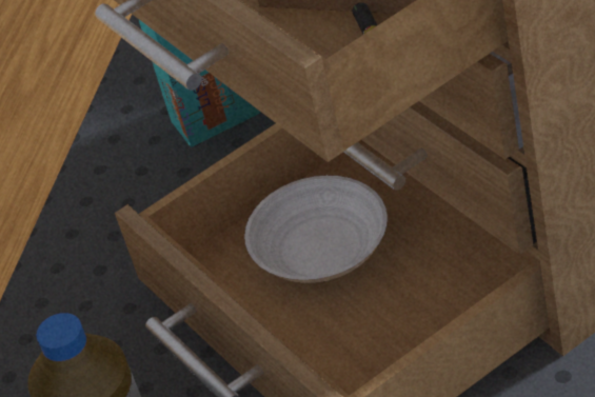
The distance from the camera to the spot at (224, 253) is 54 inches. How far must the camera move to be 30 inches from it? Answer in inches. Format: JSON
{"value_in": 24}
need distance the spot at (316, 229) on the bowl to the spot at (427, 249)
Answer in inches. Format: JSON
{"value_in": 3}
